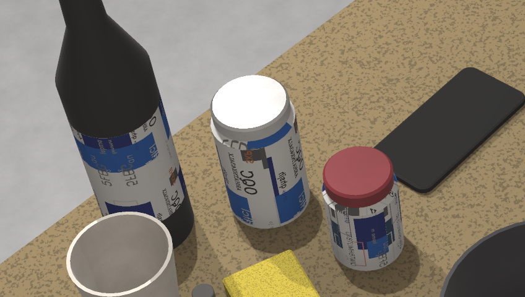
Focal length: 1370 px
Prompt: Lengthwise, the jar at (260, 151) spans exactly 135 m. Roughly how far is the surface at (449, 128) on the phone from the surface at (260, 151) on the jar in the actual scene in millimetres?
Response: 204 mm.

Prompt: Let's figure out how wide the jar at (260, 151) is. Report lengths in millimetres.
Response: 68 mm.

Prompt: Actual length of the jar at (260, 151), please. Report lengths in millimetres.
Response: I think there's been a mix-up: it looks like 135 mm, not 135 m.

